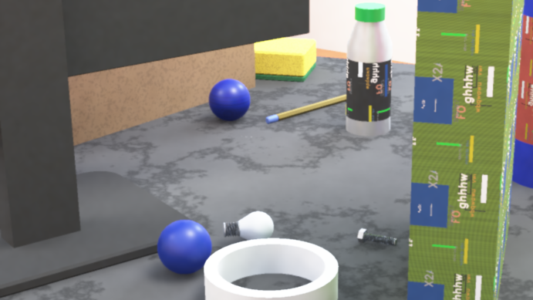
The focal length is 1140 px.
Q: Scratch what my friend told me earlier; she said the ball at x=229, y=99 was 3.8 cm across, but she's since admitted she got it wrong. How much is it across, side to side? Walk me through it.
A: Distance ≈ 114.9 cm
Opposite edges: (214, 85), (244, 114)
Span in the image = √((244 - 214)² + (114 - 85)²) = 42 px
Actual span = distance · span in the image / focal length = 114.9 · 42 / 1140 = 4.2 cm
